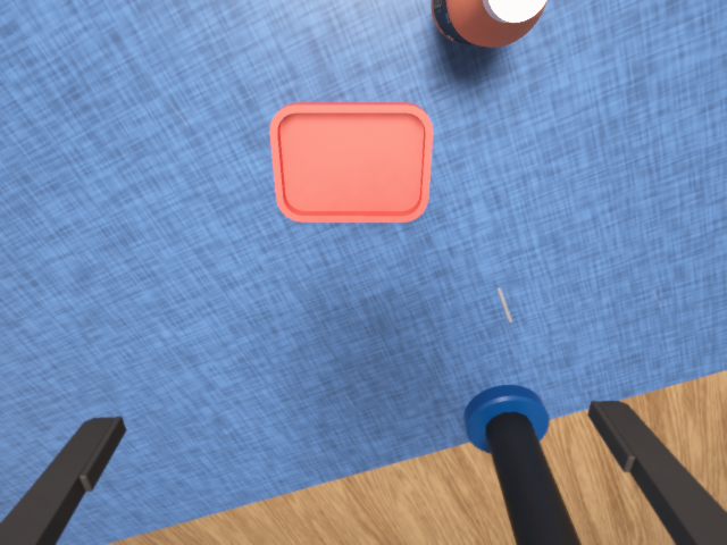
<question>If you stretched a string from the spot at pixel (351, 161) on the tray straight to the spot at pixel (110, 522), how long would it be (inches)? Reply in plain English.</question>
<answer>The distance is about 23.4 inches.</answer>
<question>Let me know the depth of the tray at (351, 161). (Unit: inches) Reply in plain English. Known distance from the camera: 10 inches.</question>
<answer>That's 10 inches.</answer>
